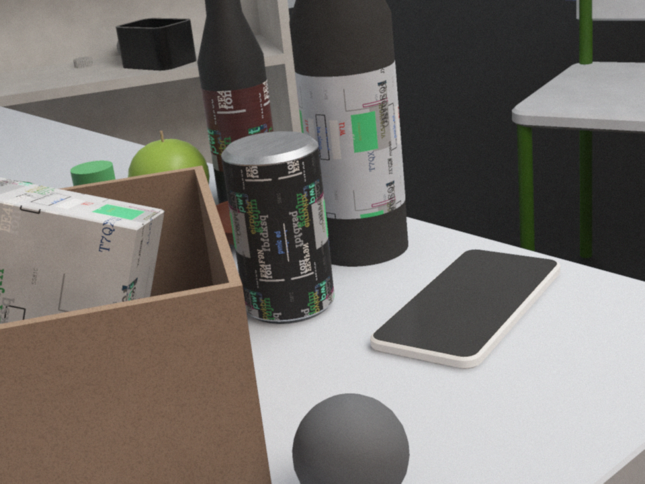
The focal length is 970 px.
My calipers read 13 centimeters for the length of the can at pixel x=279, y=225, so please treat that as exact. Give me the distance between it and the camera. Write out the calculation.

Real size ≈ 13.0 cm, as given
Edge pixels: (267, 132), (294, 322)
Apparent size = √((294 − 267)² + (322 − 132)²) = 192 px
Depth = focal length × real size ÷ apparent size = 970 × 13.0 ÷ 192 = 65.7 cm
